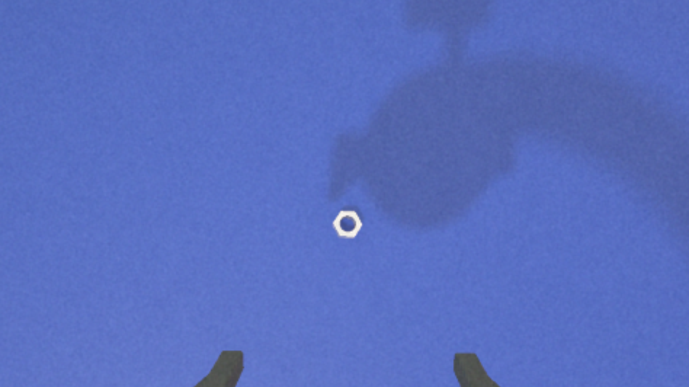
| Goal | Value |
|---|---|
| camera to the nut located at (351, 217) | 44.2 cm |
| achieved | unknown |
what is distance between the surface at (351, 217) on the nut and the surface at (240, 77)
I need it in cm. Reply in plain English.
The vector from the surface at (351, 217) on the nut to the surface at (240, 77) has a length of 12.5 cm.
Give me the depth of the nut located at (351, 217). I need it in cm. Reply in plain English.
The nut located at (351, 217) has a depth from the camera of 27.2 cm.
